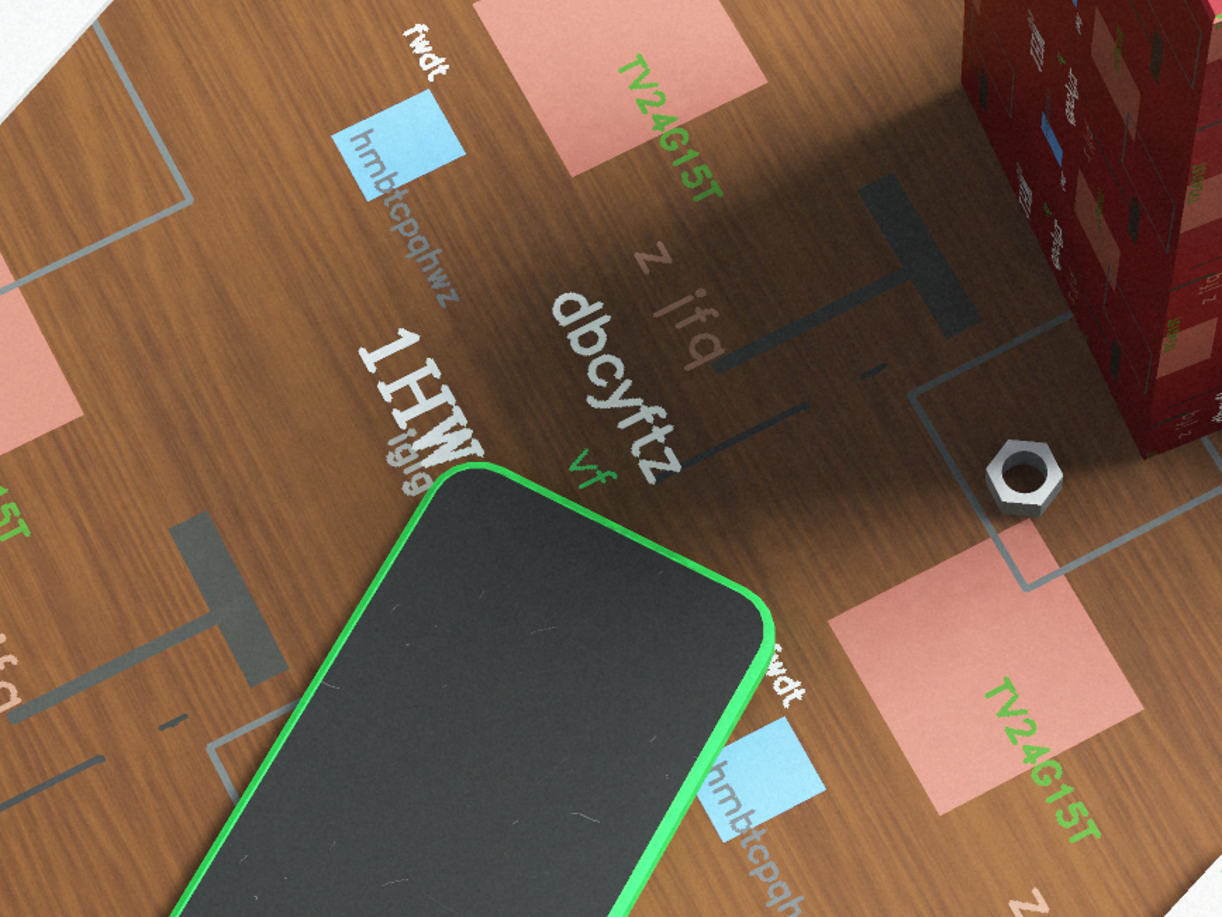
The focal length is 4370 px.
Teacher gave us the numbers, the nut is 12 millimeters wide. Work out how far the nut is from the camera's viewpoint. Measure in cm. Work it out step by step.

True size ~ 1.2 cm (given)
Opposite edges: (985, 474), (1062, 481)
Apparent size = sqrt((1062 - 985)**2 + (481 - 474)**2) = 77 px
Distance from the camera = focal length * true size / apparent size = 4370 * 1.2 / 77 = 68.1 cm
